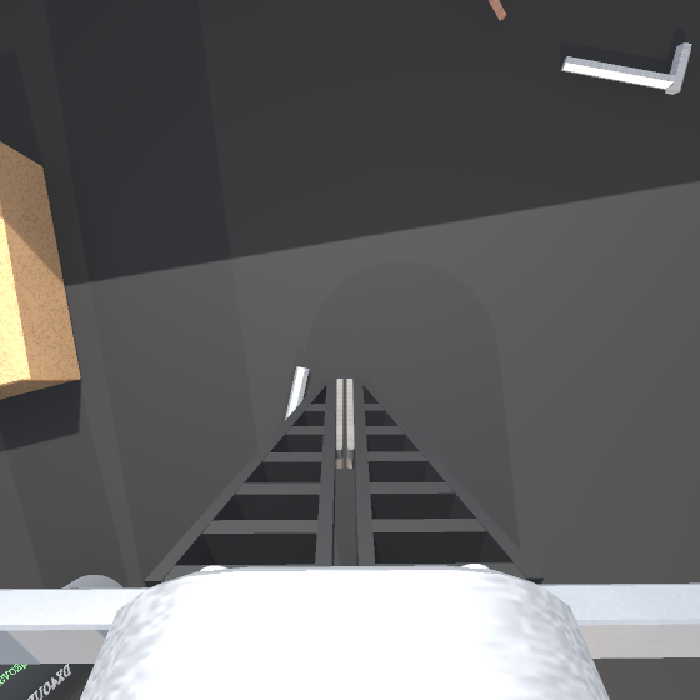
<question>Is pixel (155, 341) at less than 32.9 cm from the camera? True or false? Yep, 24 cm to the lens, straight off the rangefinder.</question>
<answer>true</answer>
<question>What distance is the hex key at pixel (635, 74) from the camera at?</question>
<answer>approximately 21.5 cm</answer>
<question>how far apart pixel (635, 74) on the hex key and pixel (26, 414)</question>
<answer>approximately 37 cm</answer>
